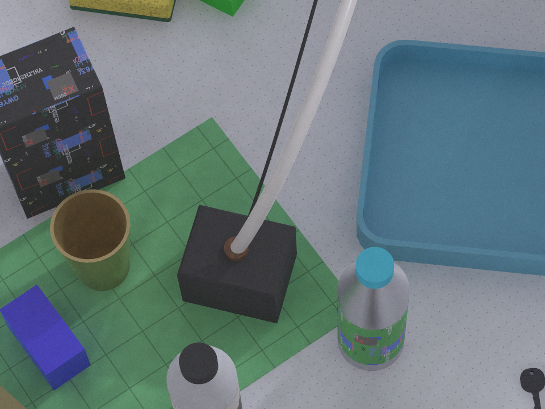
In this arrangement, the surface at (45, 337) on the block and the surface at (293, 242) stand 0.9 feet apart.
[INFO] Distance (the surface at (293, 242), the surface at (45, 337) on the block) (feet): 0.9
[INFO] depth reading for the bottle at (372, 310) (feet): 5.3
